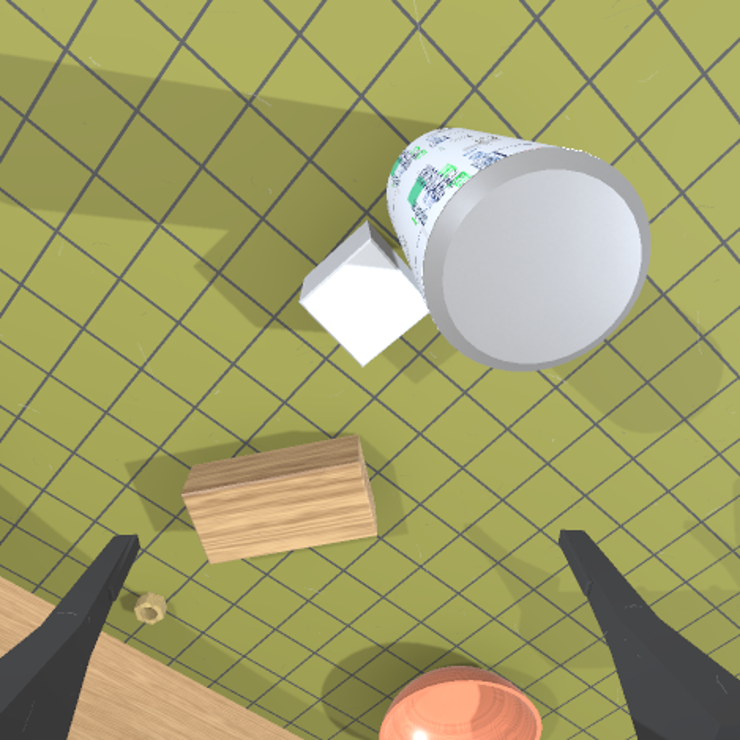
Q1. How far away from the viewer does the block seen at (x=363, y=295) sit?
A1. 232 mm

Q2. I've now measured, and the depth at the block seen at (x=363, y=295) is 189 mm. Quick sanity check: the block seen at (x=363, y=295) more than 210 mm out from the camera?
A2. no

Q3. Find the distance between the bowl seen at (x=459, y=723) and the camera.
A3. 327 mm

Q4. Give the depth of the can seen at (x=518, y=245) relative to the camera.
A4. 106 mm

